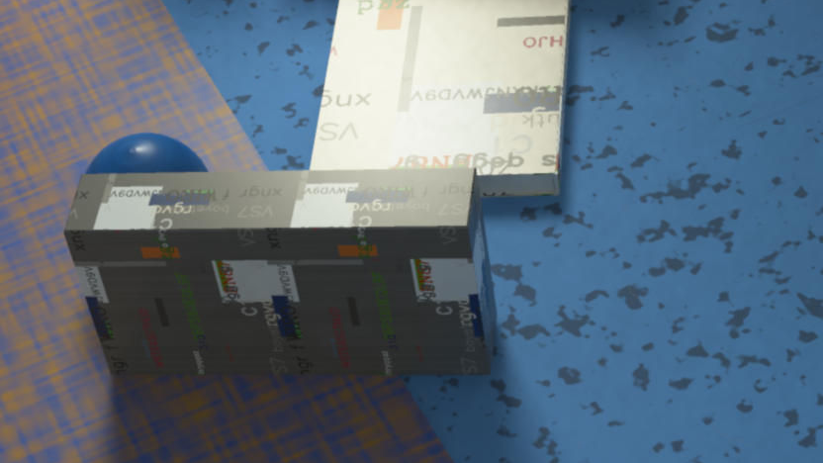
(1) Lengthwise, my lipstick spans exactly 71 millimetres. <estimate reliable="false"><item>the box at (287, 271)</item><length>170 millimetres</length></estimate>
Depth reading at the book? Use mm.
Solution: 1143
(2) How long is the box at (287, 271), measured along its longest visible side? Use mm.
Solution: 188
